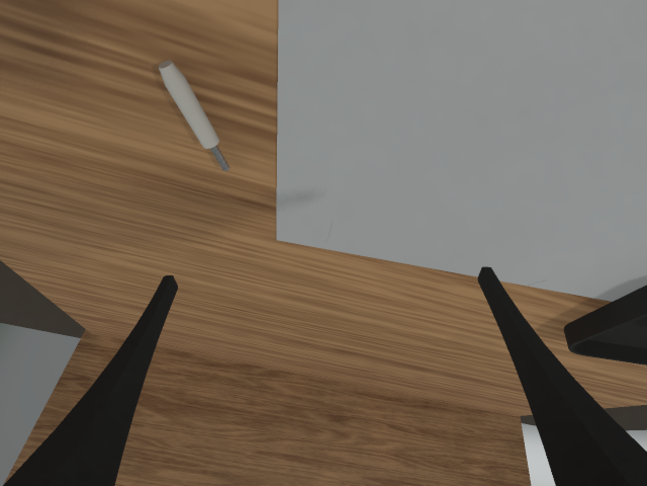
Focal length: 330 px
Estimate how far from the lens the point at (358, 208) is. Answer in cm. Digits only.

19.6

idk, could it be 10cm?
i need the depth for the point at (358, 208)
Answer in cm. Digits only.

19.6

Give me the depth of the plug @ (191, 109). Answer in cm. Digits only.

14.4

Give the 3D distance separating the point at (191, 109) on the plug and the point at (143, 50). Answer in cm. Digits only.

2.7

